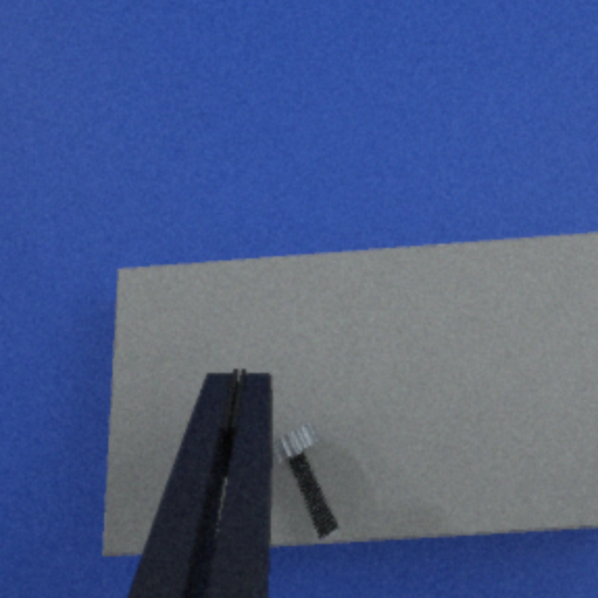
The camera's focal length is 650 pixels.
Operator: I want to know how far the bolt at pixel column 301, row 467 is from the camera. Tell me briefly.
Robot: Depth: 168 mm.
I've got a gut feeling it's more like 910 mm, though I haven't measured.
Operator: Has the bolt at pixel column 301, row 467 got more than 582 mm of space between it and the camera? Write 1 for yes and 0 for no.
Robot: 0
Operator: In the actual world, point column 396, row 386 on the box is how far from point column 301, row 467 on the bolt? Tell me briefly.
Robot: It's about 32 mm.
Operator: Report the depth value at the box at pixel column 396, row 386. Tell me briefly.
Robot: The depth is 177 mm.
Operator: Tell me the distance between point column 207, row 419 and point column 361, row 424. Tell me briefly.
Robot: About 53 mm.
